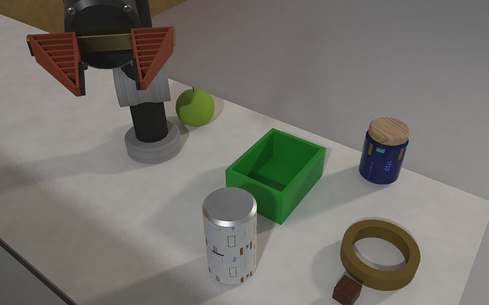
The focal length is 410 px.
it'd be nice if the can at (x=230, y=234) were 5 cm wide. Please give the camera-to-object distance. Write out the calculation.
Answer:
Physical span ≈ 6.2 cm
Opposite edges: (204, 235), (256, 235)
Span in the image = 256 - 204 = 52 px
Distance from the camera = focal length · physical span / span in the image = 410 · 6.2 / 52 = 48.9 cm
